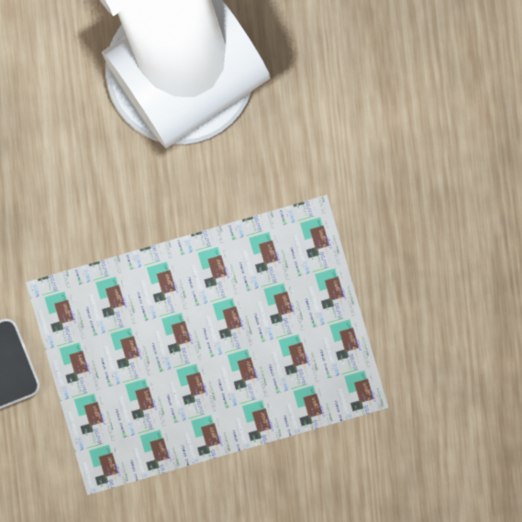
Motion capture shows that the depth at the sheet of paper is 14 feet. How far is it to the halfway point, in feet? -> 7
